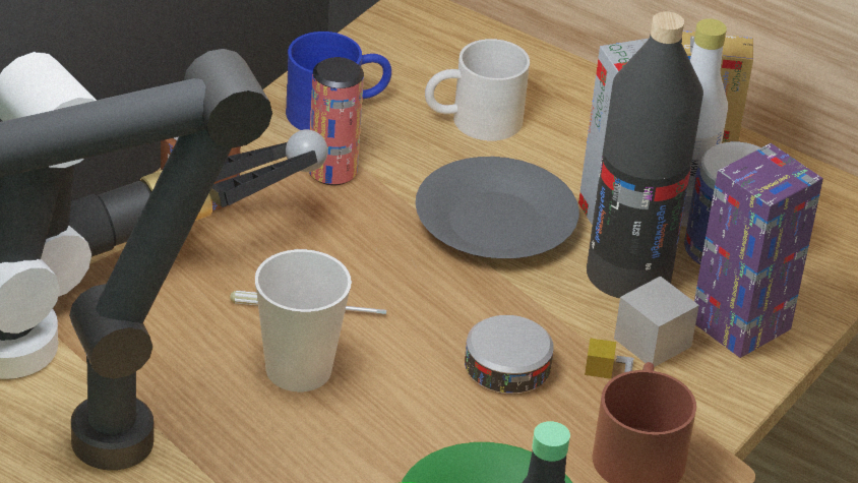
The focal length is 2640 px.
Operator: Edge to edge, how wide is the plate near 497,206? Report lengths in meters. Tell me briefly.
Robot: The width of the plate near 497,206 is 0.17 metres.
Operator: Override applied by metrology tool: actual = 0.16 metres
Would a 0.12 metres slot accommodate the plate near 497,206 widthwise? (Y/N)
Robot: N.
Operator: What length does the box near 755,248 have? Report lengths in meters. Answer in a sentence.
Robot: The true length of the box near 755,248, not its pixel size, is 0.2 metres.
